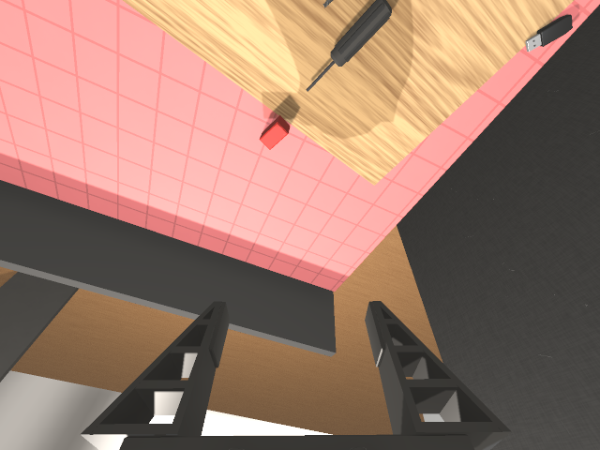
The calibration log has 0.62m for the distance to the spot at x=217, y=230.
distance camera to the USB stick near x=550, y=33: 0.35m
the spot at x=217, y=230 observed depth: 0.62m
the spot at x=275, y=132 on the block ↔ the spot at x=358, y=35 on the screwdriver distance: 0.17m
